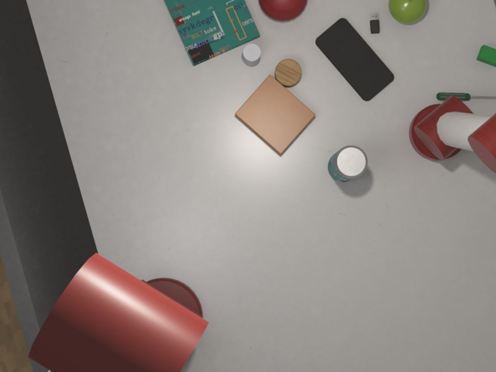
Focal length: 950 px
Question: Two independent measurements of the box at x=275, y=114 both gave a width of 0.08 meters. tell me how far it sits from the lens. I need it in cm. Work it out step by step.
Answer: Actual size ≈ 8.0 cm, as given
Edge pixels: (252, 94), (298, 135)
Size in the image = √((298 - 252)² + (135 - 94)²) = 62 px
Depth = focal length × actual size / size in the image = 950 × 8.0 / 62 = 122.6 cm
